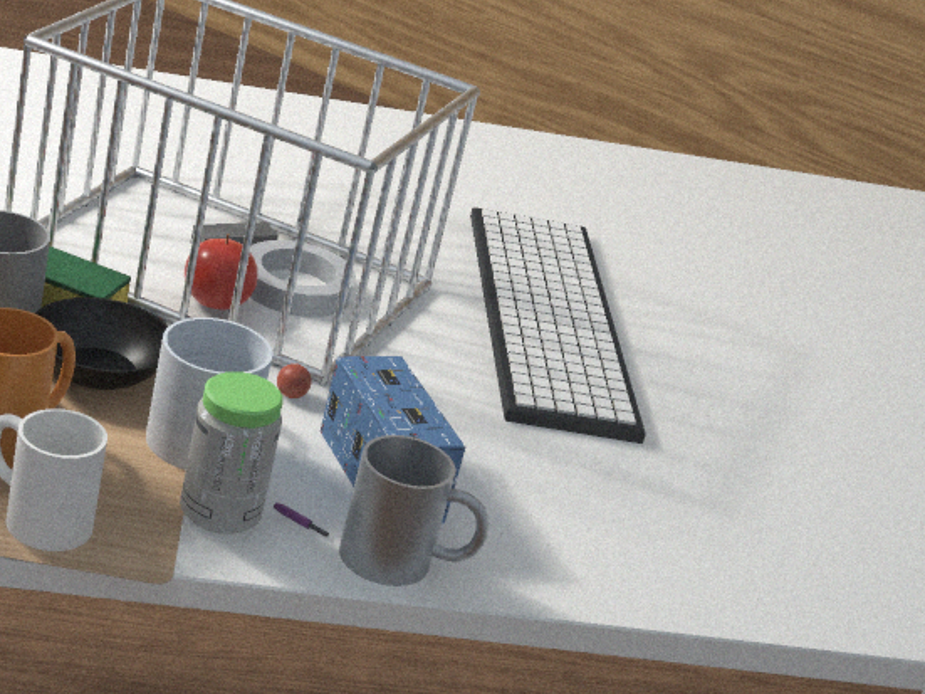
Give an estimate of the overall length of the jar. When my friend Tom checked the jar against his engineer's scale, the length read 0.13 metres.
0.13 metres, as you mentioned.
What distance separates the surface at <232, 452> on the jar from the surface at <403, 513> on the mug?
I get 0.14 metres.
